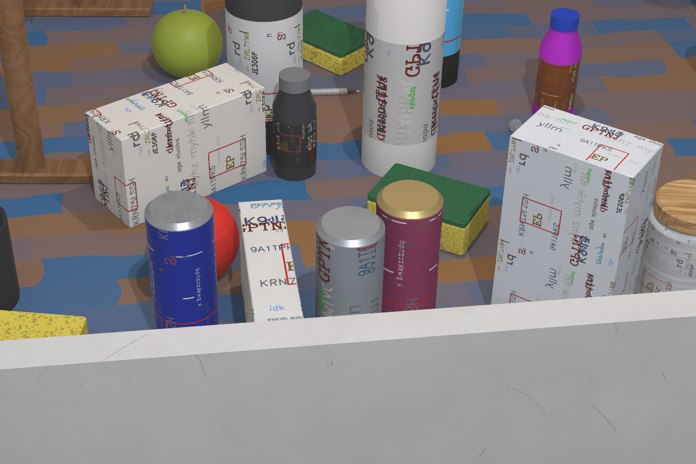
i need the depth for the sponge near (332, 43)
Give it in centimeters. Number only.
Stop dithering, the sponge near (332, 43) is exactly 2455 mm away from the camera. 245.5
